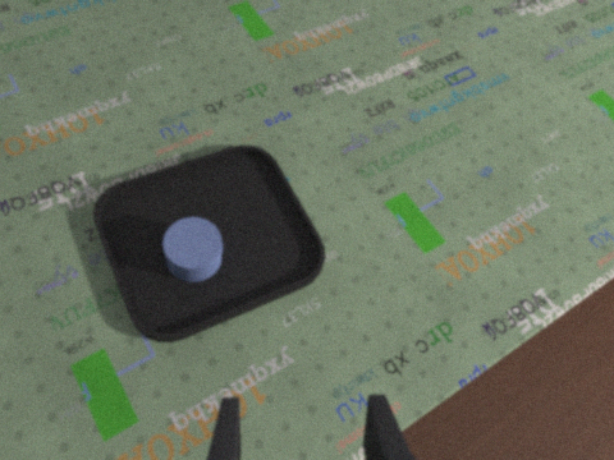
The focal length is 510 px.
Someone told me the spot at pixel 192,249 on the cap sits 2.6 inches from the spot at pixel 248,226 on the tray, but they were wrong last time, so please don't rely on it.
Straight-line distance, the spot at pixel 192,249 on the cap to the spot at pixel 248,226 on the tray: 2.5 inches.
